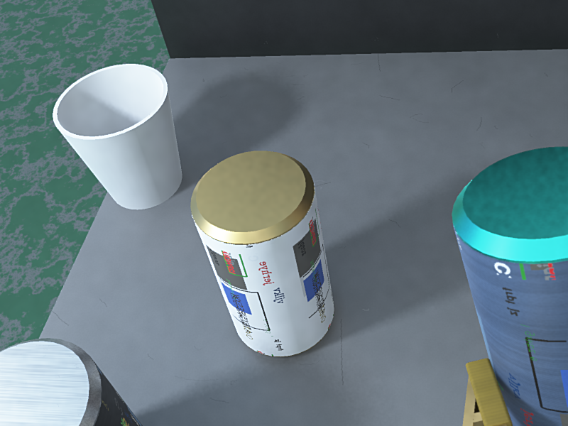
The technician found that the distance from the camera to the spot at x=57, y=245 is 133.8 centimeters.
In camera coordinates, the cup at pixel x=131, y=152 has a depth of 40.7 centimeters.
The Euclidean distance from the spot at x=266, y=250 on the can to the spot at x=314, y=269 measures 4.1 centimeters.
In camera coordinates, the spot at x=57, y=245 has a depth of 133.8 centimeters.
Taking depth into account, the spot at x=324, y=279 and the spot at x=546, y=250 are 19.2 centimeters apart.
